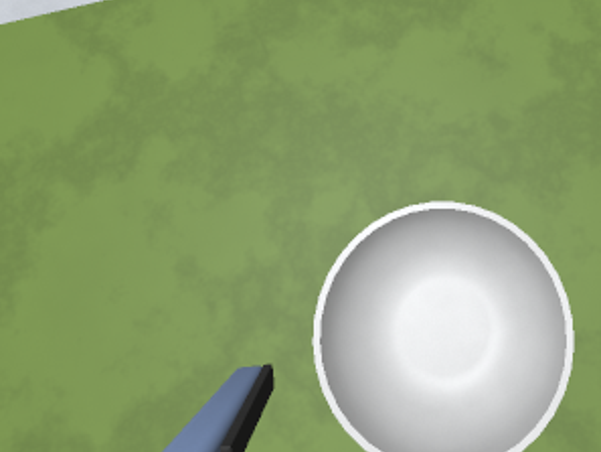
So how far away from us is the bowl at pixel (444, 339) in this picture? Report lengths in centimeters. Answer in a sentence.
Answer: The camera sees the bowl at pixel (444, 339) at a depth of 25.7 cm.
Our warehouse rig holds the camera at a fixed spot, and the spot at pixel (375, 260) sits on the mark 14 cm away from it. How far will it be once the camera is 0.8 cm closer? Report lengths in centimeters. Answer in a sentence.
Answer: That comes to 13.2 cm.
